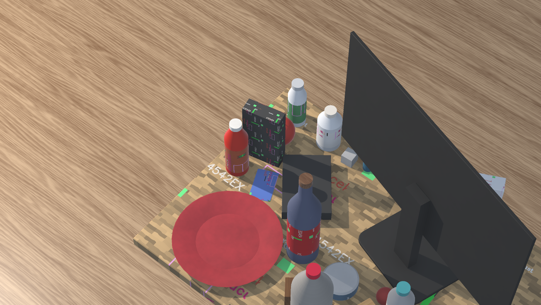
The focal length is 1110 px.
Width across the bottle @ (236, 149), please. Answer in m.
0.06 m

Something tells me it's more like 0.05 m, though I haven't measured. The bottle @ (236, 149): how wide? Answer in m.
0.06 m

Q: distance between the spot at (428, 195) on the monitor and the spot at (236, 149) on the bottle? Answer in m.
0.51 m

